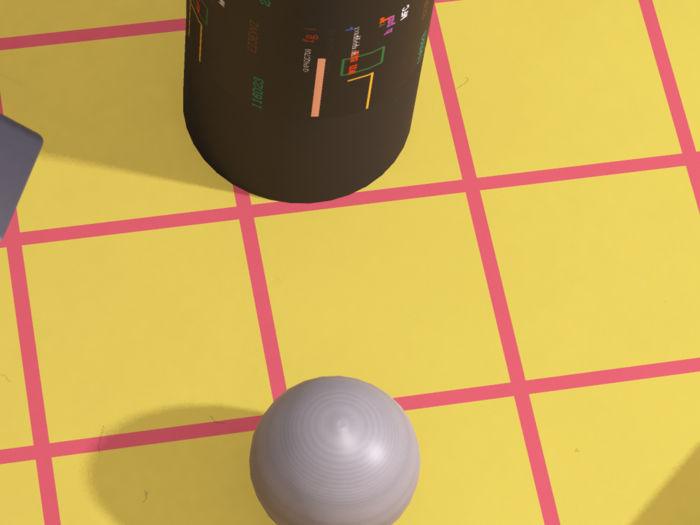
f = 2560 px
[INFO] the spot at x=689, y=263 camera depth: 25.7 in.
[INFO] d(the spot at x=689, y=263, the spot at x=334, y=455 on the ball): 5 in.
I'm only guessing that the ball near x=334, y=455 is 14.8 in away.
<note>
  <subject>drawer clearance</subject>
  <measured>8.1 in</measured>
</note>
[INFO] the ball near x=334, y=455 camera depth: 22.6 in.
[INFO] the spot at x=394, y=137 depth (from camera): 25.4 in.
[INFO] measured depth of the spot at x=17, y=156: 12.5 in.
